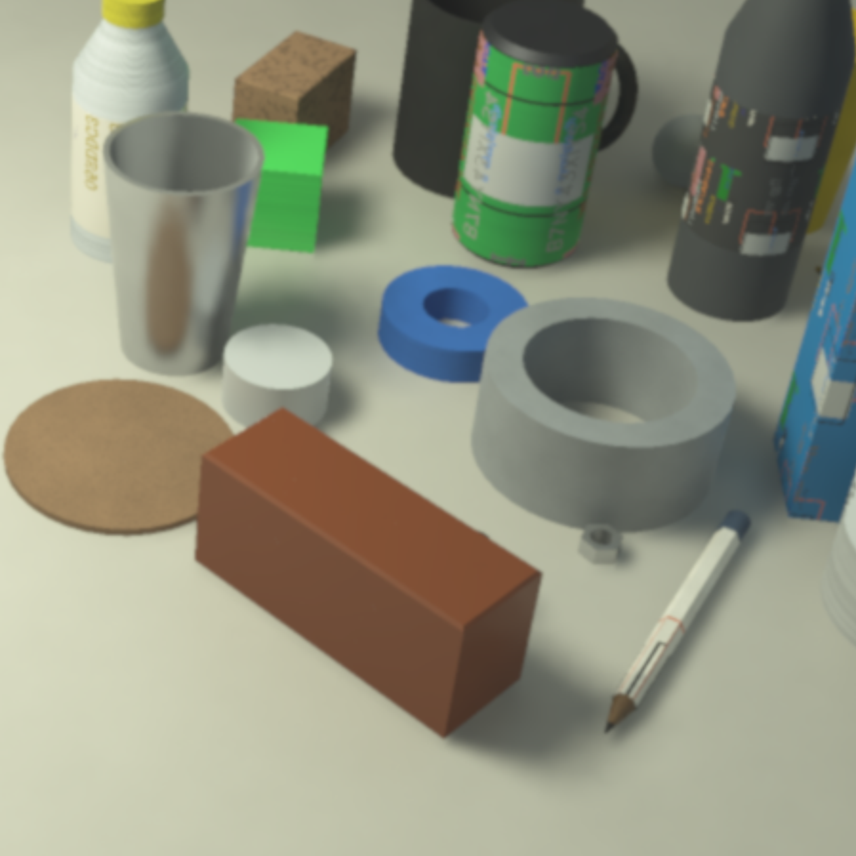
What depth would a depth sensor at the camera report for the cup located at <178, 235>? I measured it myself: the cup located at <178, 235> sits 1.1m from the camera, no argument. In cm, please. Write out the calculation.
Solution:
Depth = 110.0 cm (given)
No estimate is needed, so the answer is 110.0 cm.
